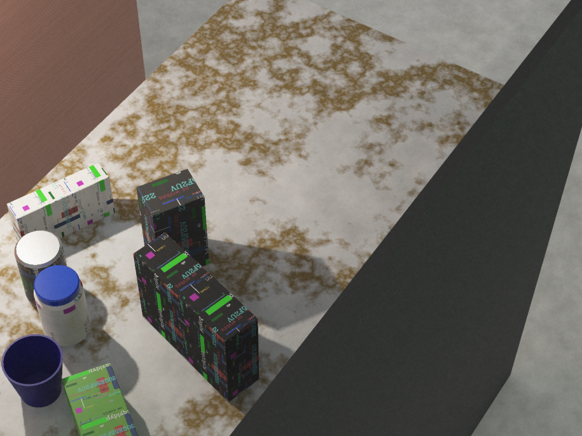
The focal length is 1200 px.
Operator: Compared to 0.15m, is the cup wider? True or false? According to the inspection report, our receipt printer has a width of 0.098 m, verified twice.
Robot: False.
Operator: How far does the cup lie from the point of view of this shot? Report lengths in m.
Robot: 1.82m.
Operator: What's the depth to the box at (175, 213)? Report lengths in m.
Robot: 1.82m.
